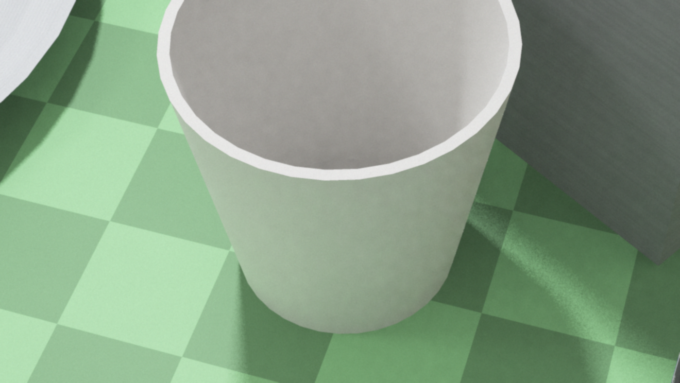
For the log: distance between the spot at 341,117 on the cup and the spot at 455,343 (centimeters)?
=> roughly 7.4 centimetres
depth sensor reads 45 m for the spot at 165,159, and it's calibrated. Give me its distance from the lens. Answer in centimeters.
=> Roughly 44.9 centimetres. The 45 m figure must have the wrong number or unit.
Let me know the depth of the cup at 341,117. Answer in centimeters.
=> 43.1 centimetres or so.
